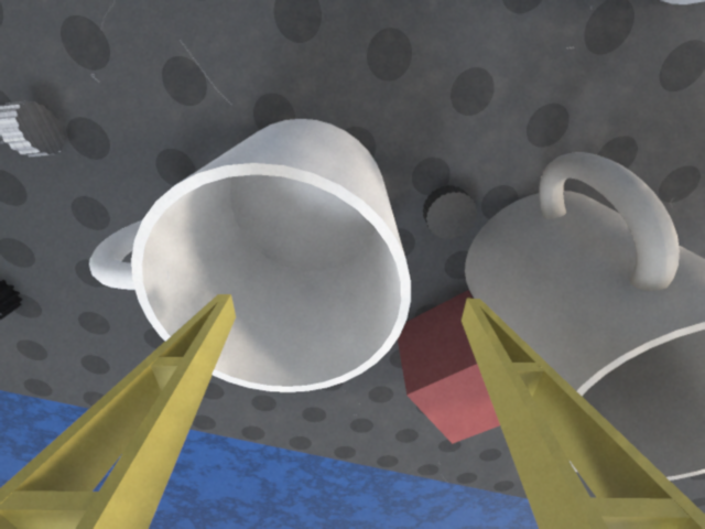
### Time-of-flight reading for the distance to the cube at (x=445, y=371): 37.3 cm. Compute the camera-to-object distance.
37.3 cm

